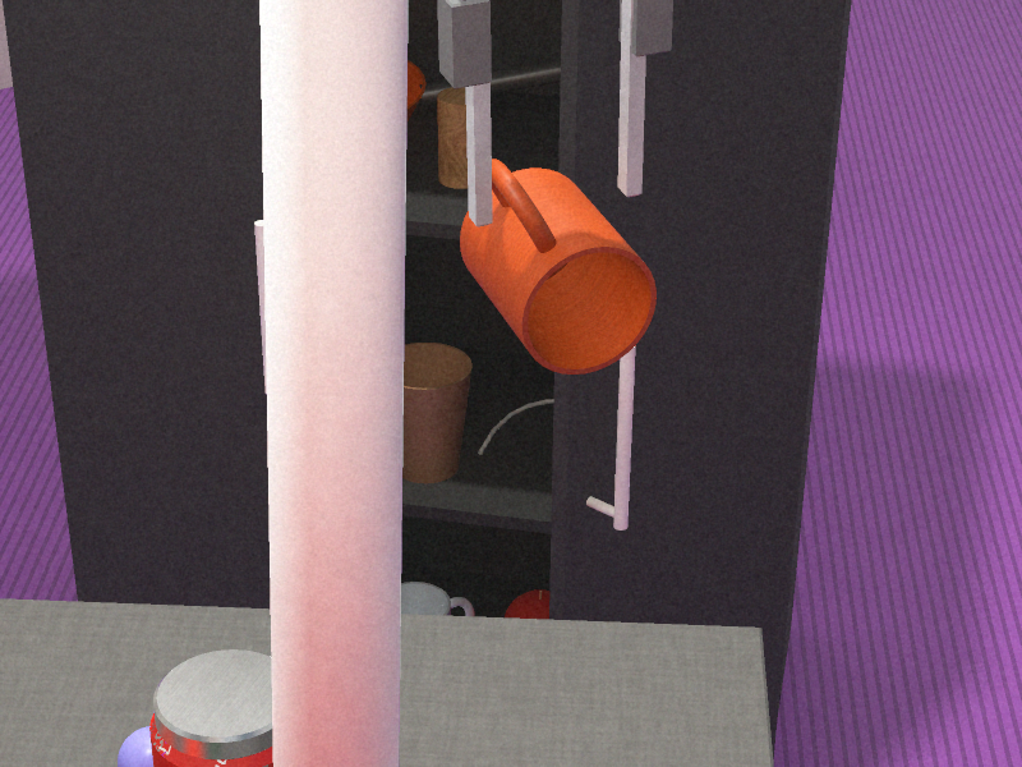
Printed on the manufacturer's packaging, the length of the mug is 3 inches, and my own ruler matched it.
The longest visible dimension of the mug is 3 inches.
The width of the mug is 2 inches.
